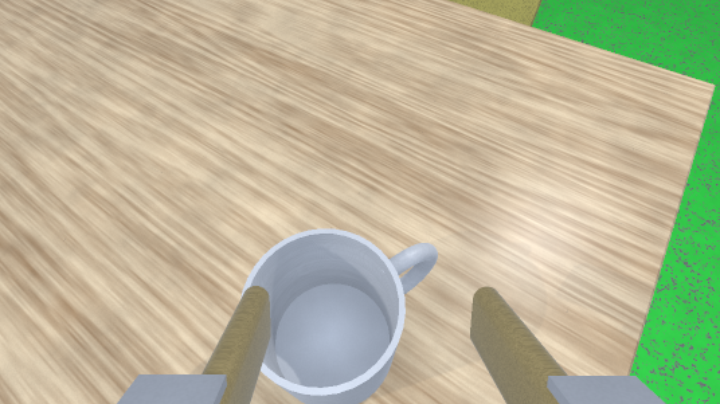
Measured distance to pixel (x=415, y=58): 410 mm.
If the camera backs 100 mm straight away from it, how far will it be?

510 mm

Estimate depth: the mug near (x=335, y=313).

About 262 mm

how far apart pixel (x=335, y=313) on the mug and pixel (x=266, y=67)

About 276 mm

